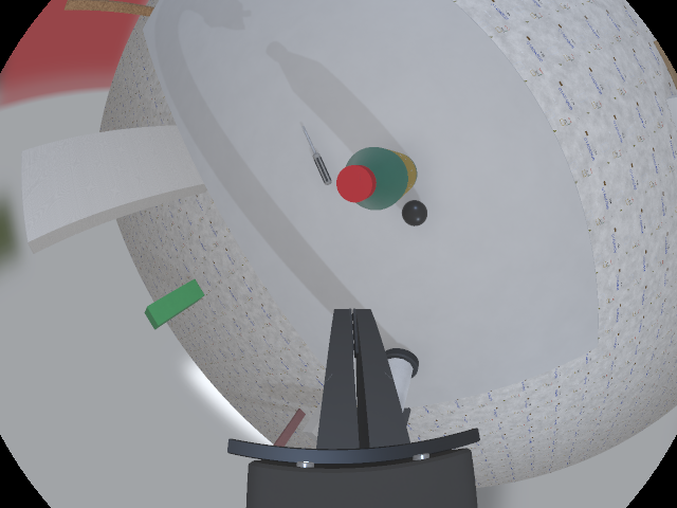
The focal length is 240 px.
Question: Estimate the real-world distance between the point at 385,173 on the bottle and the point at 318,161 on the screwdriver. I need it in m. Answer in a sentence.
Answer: It comes to 0.213 m.

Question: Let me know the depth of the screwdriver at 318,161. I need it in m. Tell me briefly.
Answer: 0.382 m.

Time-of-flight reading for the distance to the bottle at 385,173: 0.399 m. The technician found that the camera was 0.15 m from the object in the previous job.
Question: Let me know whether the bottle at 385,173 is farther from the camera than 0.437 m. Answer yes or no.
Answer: no

